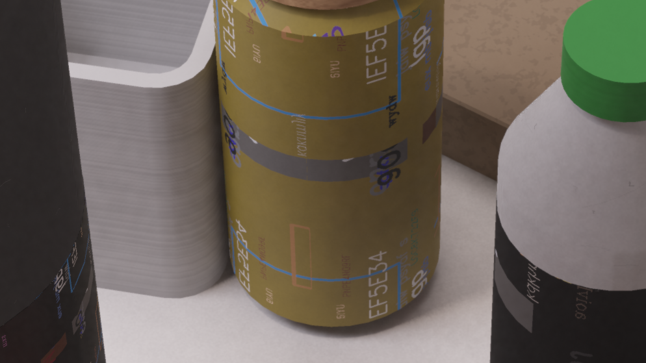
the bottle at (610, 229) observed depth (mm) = 640
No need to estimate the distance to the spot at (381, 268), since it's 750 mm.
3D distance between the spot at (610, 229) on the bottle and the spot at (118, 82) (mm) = 145
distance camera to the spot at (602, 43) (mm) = 642
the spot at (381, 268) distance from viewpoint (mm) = 750
